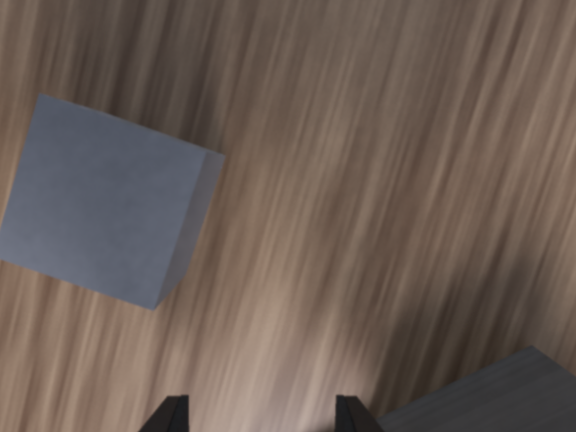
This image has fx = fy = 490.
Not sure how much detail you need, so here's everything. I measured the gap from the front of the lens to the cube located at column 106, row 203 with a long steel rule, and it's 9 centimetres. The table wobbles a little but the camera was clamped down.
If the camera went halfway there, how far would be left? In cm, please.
That comes to 4.5cm.

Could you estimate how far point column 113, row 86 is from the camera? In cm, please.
Depth: 11.8cm.

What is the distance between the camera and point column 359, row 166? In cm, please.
The camera is 12.1cm from point column 359, row 166.

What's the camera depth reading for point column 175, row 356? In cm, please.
The depth is 12.5cm.

